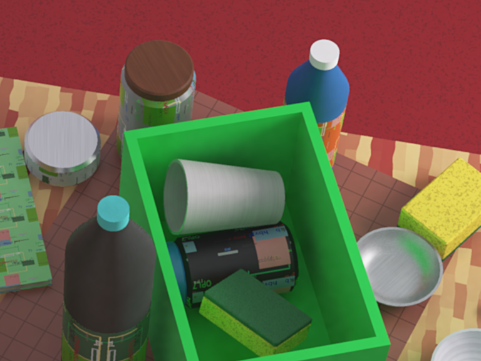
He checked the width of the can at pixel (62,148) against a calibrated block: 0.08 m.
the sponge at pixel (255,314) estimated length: 0.1 m
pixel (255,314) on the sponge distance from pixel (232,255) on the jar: 0.09 m
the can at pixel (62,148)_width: 0.08 m
